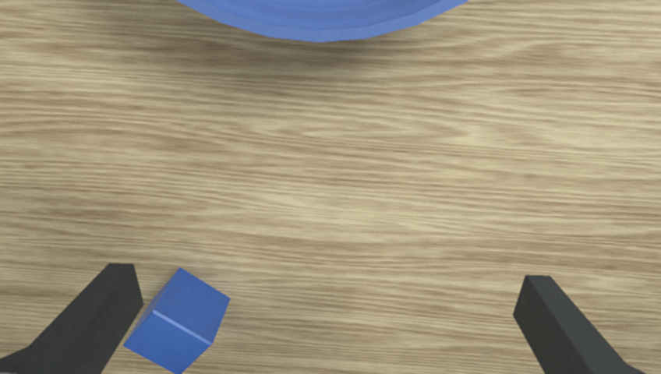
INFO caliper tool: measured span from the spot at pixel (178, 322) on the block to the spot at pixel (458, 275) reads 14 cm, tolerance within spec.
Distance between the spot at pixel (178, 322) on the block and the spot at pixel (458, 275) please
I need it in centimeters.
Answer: A string stretched from the spot at pixel (178, 322) on the block to the spot at pixel (458, 275) would measure 14 cm.
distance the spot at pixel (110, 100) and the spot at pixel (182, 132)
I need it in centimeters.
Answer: The straight-line distance between the spot at pixel (110, 100) and the spot at pixel (182, 132) is 3.2 cm.
